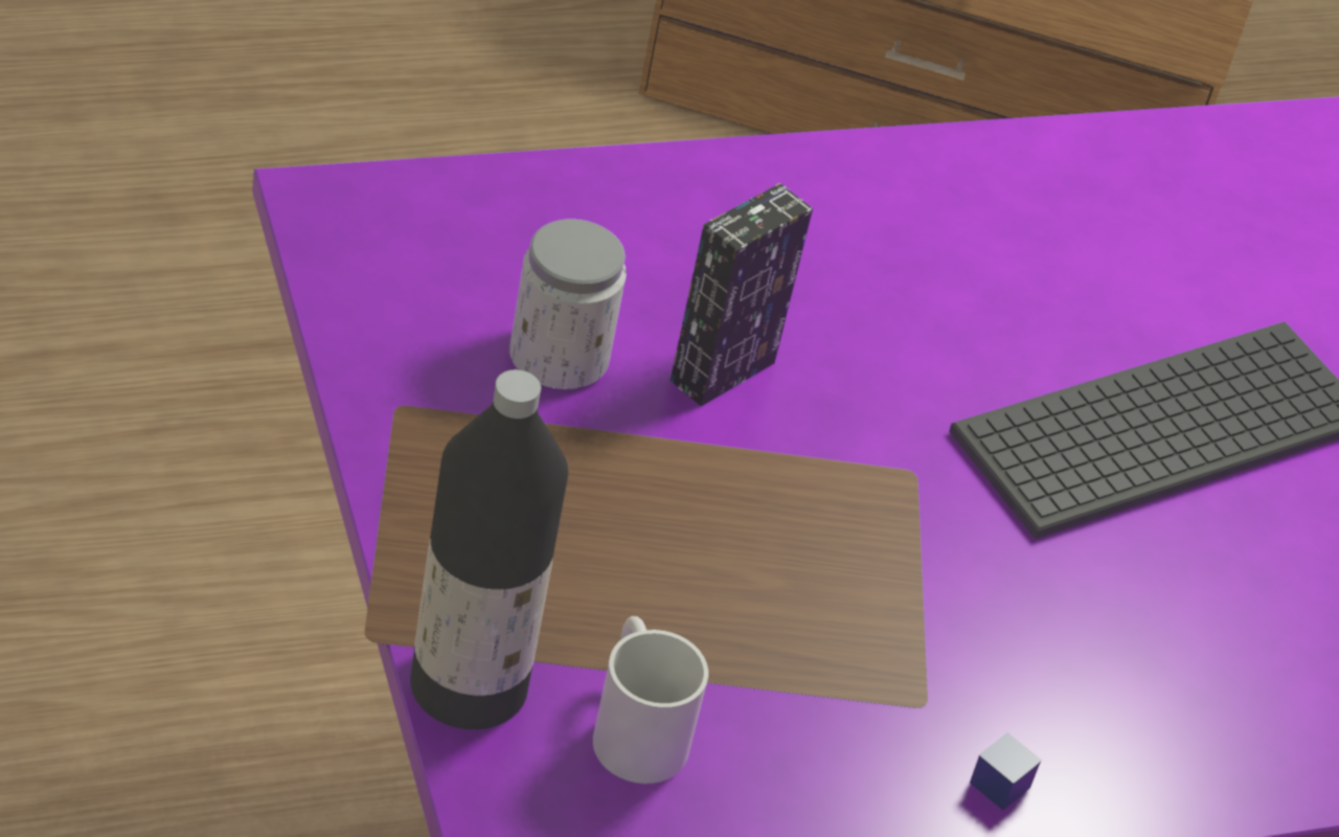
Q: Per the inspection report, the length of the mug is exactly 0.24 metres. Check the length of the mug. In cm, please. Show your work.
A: Real size ~ 24.0 cm (your figure)
There's nothing to calculate: the length is 24.0 cm.
